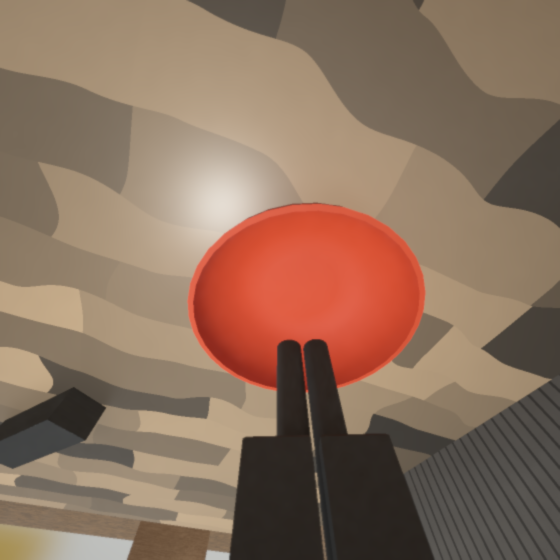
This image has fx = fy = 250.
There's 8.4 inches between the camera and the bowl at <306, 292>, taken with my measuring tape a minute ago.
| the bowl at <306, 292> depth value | 8.4 inches |
